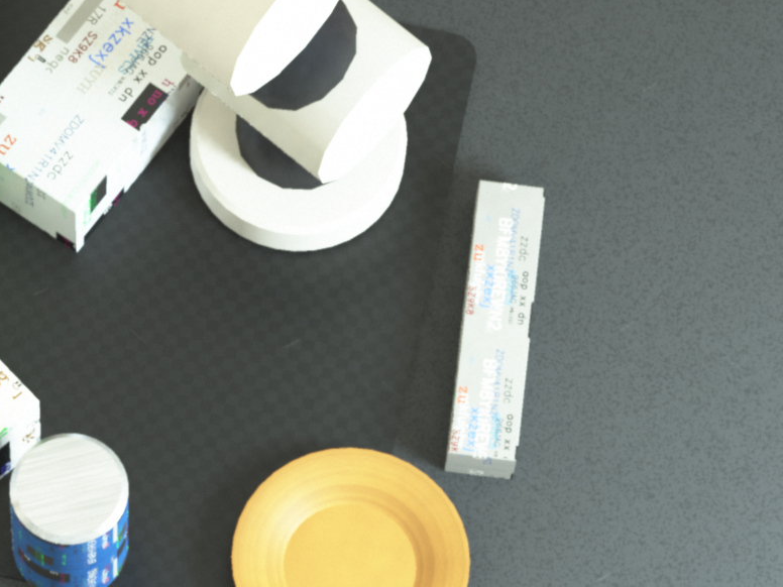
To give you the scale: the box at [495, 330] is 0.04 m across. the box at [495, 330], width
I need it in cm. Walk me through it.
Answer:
Physical size = 4.0 cm (as stated)
So the width is 4.0 cm.
